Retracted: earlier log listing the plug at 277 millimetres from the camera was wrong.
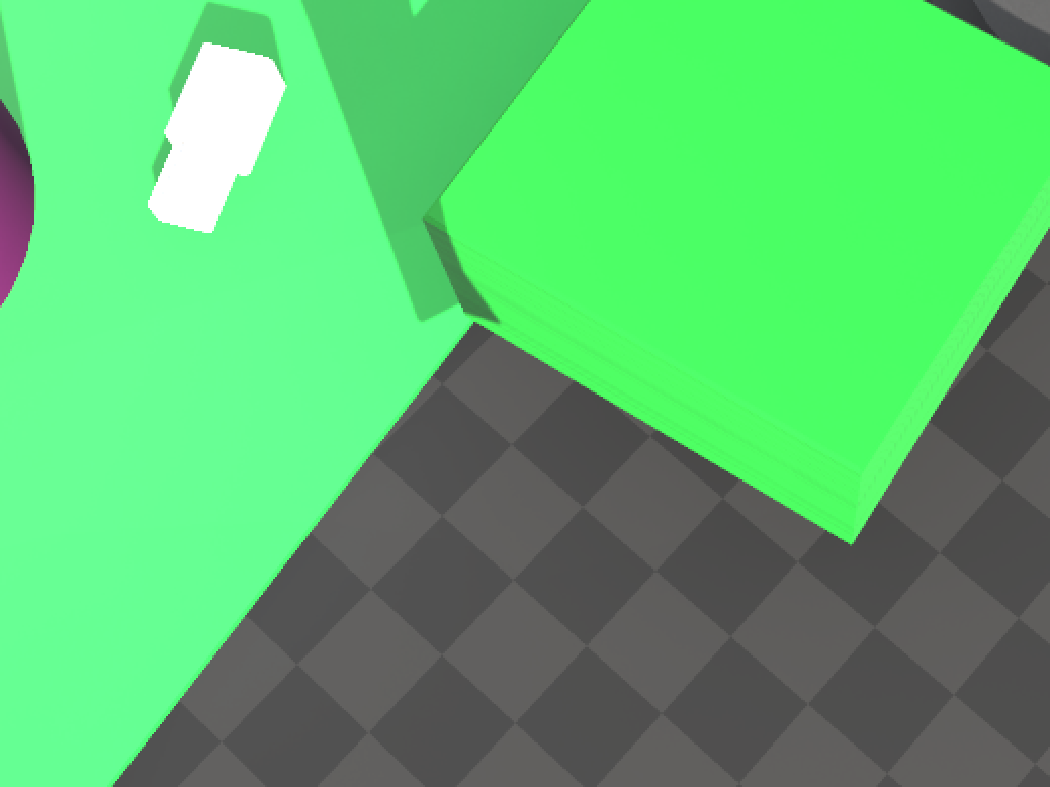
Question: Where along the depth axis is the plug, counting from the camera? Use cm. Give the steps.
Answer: Real size ≈ 3.8 cm
Endpoints: (178, 223), (248, 53)
Size in the image = √((248 − 178)² + (223 − 53)²) = 184 px
Focal length ≈ 1750 px
Depth = focal length × real size ÷ size in the image = 1750 × 3.8 ÷ 184 = 36.1 cm
